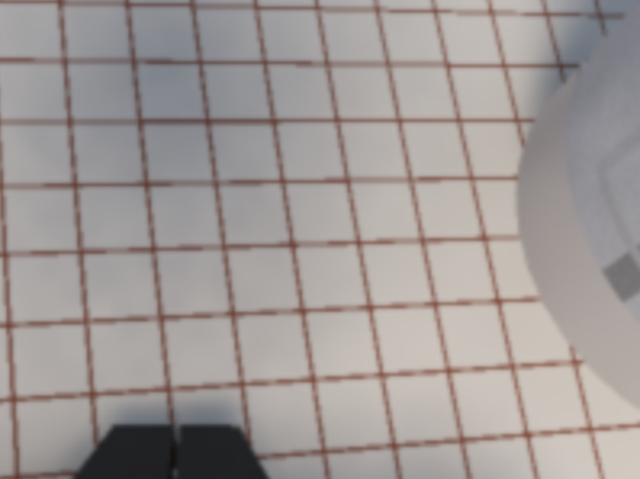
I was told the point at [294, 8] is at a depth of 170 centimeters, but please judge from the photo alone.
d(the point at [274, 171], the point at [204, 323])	2.5 centimeters
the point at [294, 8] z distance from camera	16 centimeters
